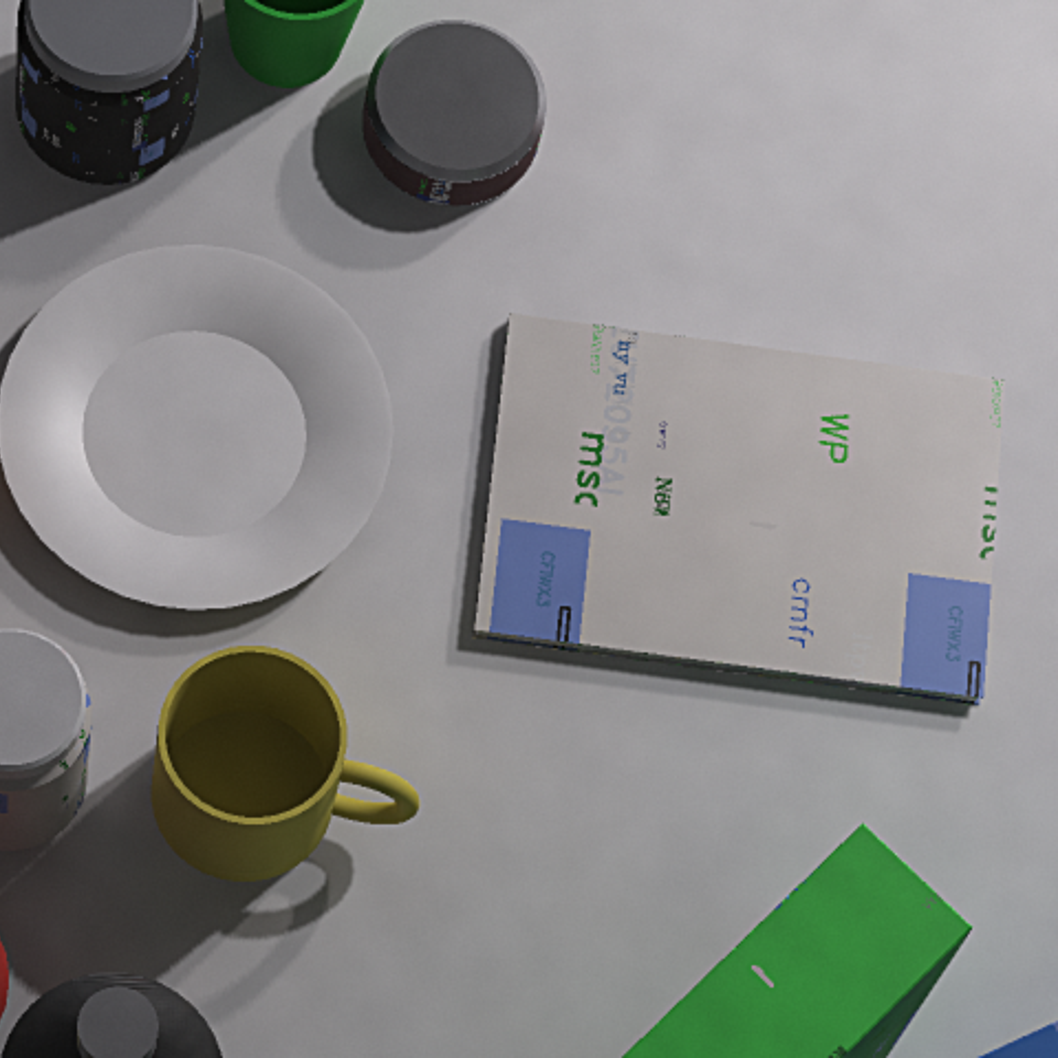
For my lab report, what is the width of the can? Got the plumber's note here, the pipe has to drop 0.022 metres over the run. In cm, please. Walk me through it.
Depth ≈ 222.3 cm
Edges: (366, 90), (541, 134)
Apparent size = √((541 − 366)² + (134 − 90)²) = 180 px
Focal length ≈ 4750 px
True size = depth × apparent size ÷ focal length = 222.3 × 180 ÷ 4750 = 8.4 cm
